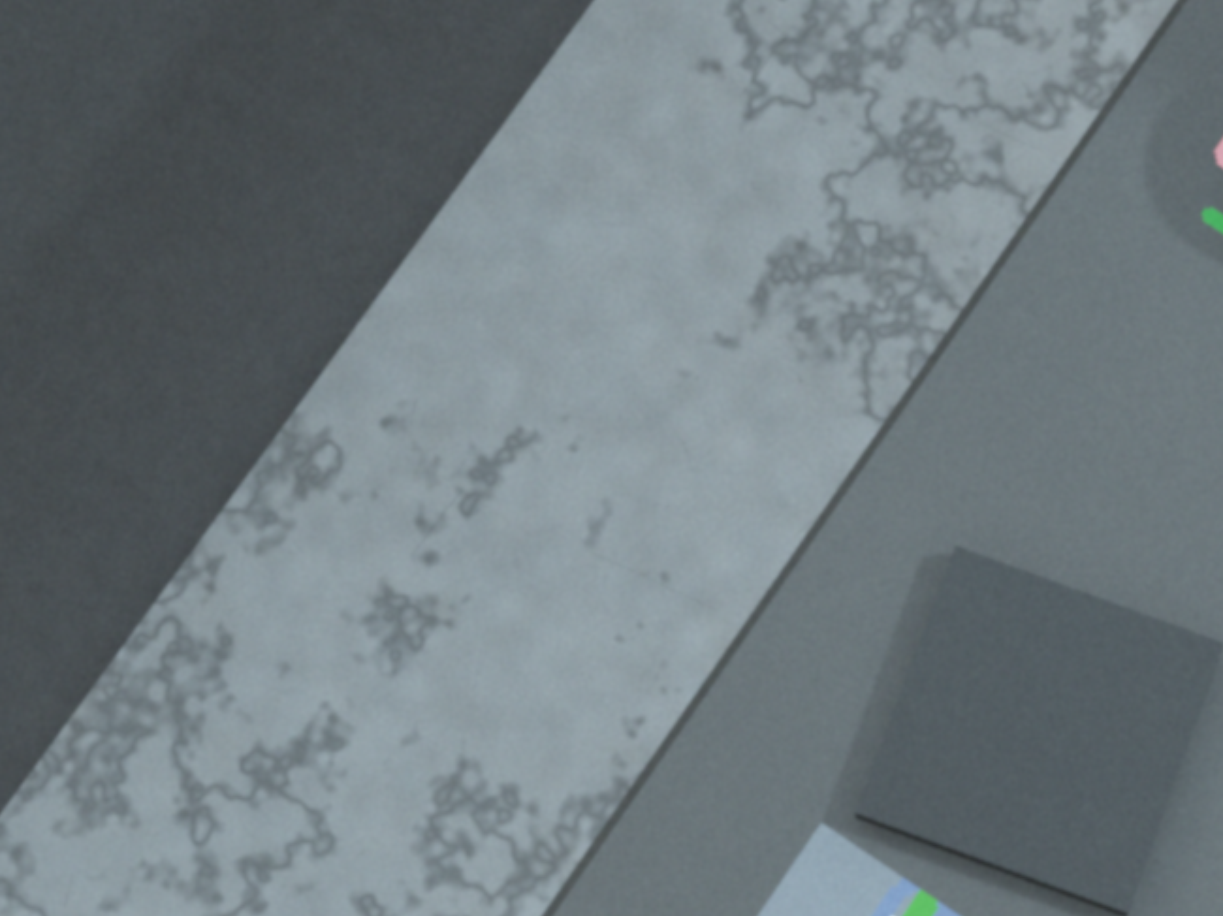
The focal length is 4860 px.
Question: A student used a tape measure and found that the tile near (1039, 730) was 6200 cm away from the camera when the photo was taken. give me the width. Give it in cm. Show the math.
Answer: 6200 cm can't be right, so I'll go by the picture.
Distance: about 88.0 cm
Opposite edges: (905, 682), (1175, 780)
Size in the image = sqrt((1175 - 905)^2 + (780 - 682)^2) = 287 px
True size = distance * size in the image / focal length = 88.0 * 287 / 4860 = 5.2 cm
